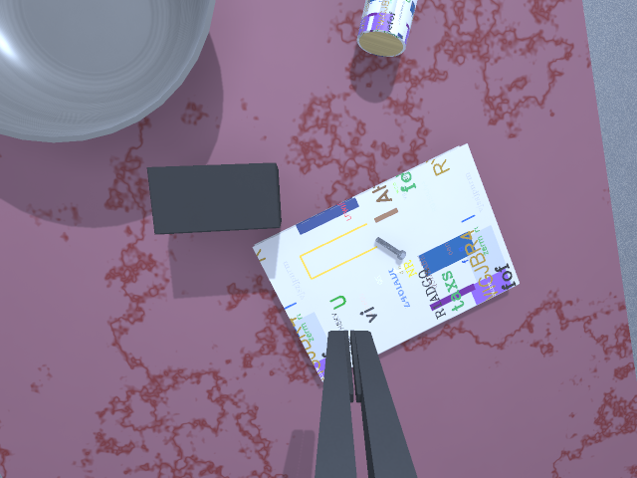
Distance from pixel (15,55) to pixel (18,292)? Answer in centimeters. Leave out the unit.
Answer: 15.8
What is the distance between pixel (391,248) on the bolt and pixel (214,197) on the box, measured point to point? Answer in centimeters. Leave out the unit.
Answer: 12.7
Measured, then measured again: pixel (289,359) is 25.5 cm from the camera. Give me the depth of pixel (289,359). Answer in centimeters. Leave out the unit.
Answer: 25.5
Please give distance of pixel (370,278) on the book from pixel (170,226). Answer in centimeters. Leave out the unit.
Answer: 14
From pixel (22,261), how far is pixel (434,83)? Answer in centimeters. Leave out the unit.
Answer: 32.2
